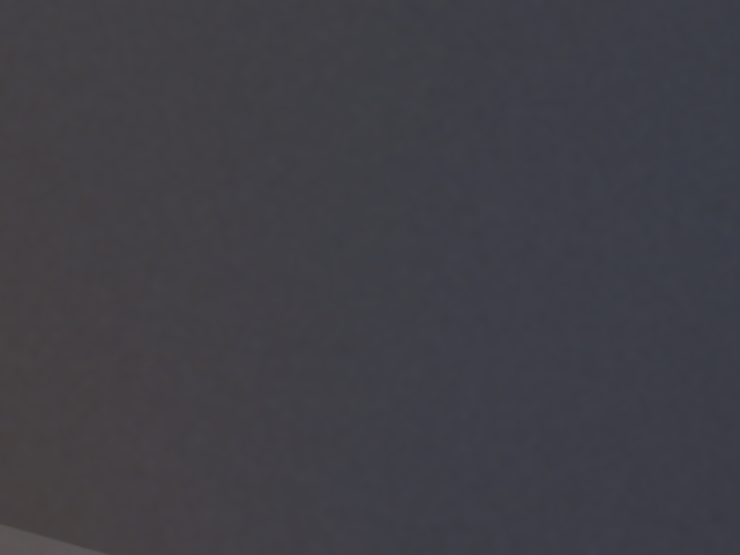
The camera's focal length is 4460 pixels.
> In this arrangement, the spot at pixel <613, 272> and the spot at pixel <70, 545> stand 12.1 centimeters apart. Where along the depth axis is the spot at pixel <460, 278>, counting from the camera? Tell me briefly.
66.9 centimeters from the camera.
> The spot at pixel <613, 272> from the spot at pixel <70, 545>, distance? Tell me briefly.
Straight line: 12.1 centimeters.
